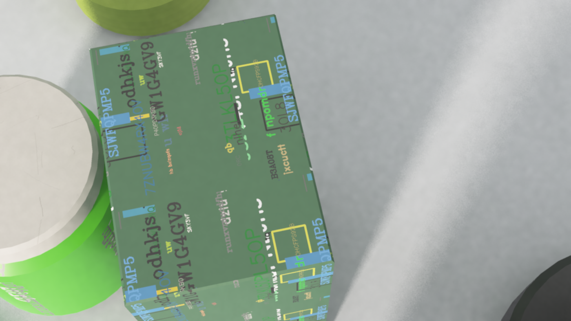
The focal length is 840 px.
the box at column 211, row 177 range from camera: 27.9 cm.
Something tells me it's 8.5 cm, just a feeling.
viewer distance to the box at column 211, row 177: 27.9 cm.
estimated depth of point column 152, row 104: 29 cm.
